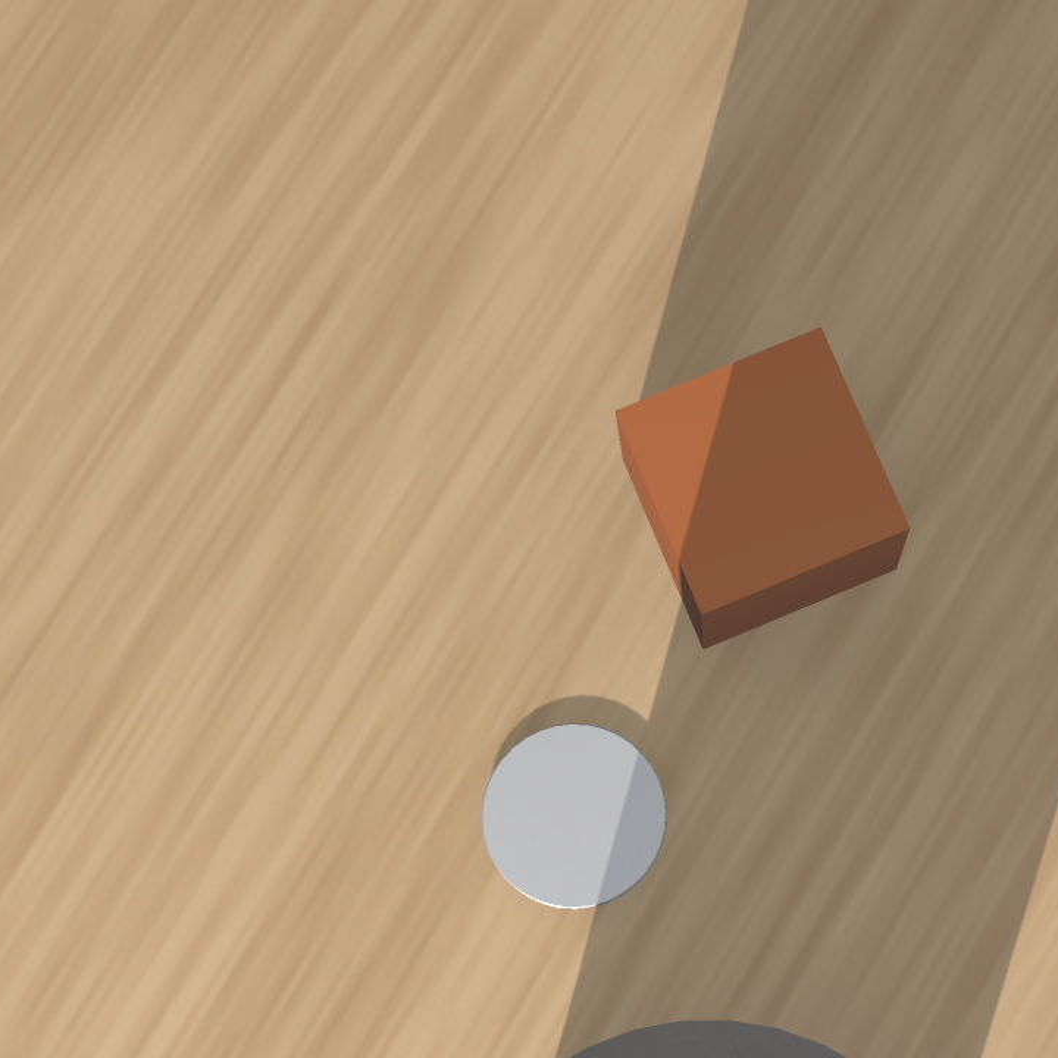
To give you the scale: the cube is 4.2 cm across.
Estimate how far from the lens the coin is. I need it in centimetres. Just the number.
52.7
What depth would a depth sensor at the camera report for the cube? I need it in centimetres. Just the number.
50.1
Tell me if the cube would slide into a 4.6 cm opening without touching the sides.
yep
